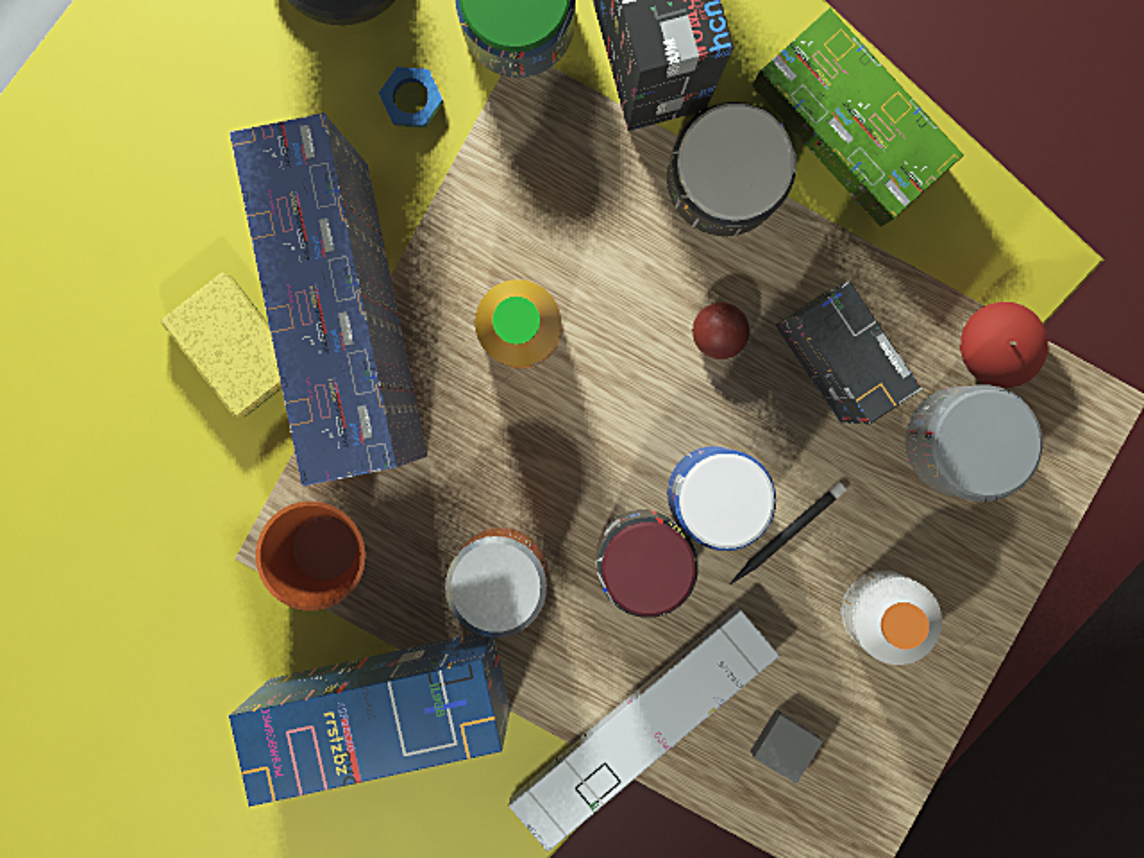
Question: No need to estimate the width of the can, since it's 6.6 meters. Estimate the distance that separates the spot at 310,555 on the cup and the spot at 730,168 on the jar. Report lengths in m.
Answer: about 0.4 meters

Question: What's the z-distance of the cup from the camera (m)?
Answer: about 1.68 meters

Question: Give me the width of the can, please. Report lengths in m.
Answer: It looks closer to 0.07 meters, so I'd double-check that 6.6 meters.

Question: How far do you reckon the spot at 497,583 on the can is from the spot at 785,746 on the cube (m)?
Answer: about 0.24 meters

